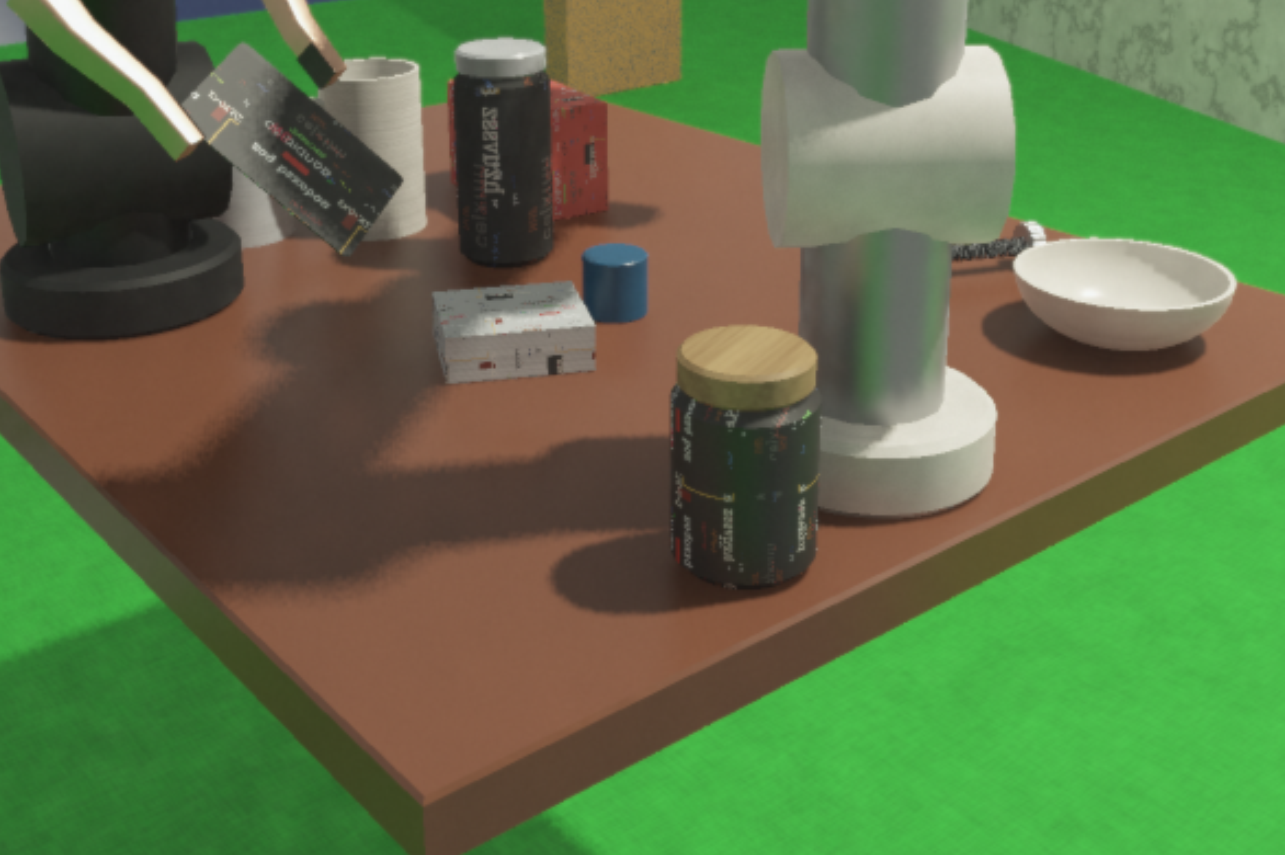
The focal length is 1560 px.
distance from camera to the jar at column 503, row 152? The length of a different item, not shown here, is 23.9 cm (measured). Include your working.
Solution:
Real size ≈ 14.3 cm
Endpoints: (499, 39), (506, 265)
Size in the image = √((506 − 499)² + (265 − 39)²) = 226 px
Distance from the camera = focal length × real size / size in the image = 1560 × 14.3 / 226 = 98.7 cm
